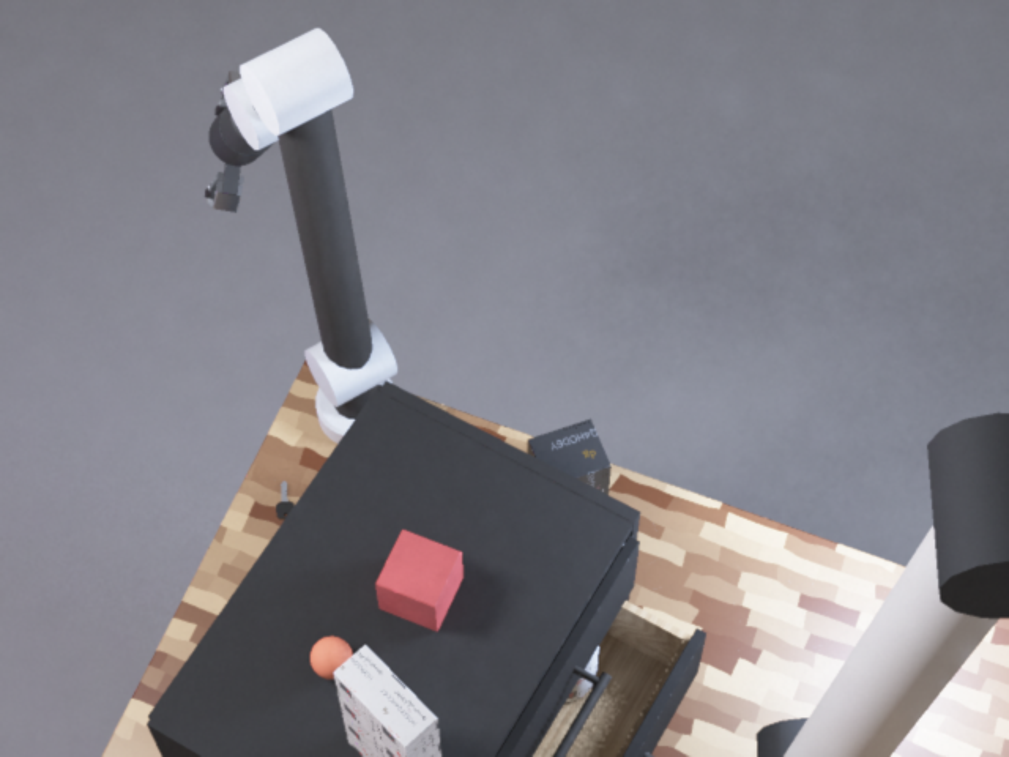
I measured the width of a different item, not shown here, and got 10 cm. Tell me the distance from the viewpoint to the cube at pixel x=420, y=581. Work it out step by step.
Physical span ≈ 7.2 cm
Edge pixels: (384, 566), (455, 594)
Apparent span = sqrt((455 - 384)^2 + (594 - 566)^2) = 76 px
Focal length ≈ 2010 px
Distance = focal length * physical span / apparent span = 2010 * 7.2 / 76 = 190.4 cm
